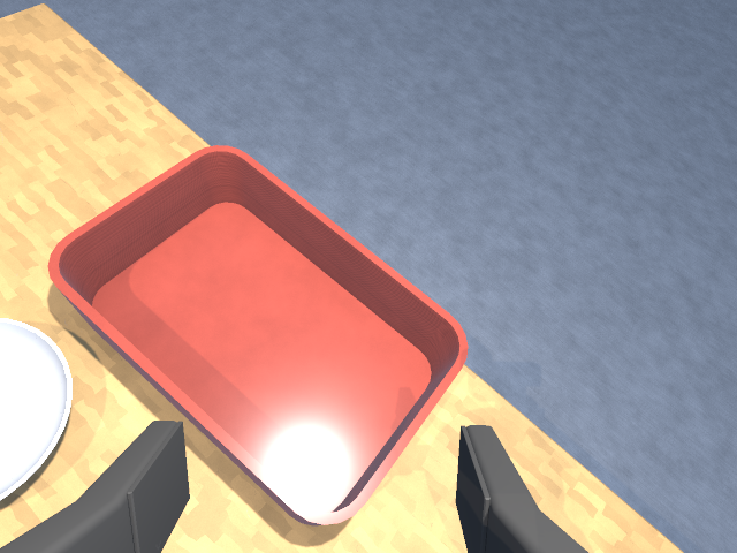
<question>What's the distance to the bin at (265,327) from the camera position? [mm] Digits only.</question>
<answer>398</answer>
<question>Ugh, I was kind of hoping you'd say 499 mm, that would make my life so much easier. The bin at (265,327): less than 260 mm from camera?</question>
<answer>no</answer>
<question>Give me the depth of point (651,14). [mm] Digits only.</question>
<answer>2166</answer>
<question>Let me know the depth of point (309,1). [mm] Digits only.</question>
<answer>1737</answer>
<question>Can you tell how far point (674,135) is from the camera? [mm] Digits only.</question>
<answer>1770</answer>
